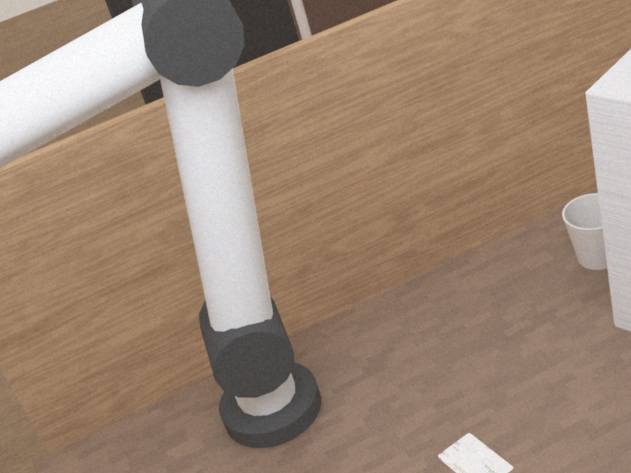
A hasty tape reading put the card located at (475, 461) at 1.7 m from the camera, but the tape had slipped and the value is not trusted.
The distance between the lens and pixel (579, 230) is 1.55 m.
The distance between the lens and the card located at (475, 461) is 1.36 m.
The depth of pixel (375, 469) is 1.39 m.
